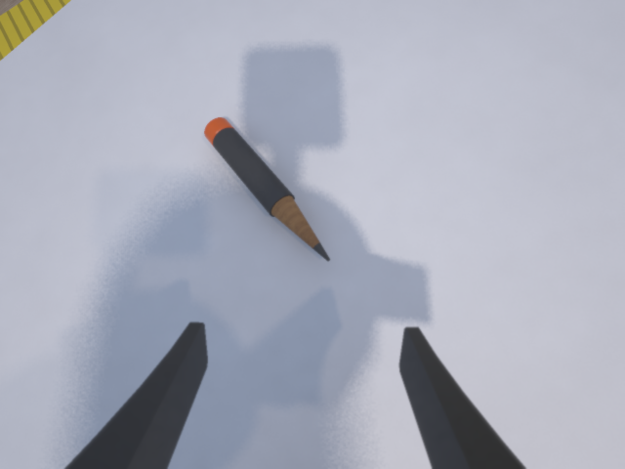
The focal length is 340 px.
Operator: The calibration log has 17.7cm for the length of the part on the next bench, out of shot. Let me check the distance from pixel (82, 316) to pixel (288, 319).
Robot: Roughly 10.6cm.
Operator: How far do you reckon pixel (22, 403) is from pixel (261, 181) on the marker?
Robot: Roughly 15.5cm.
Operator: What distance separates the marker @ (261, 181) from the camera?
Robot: Roughly 16cm.
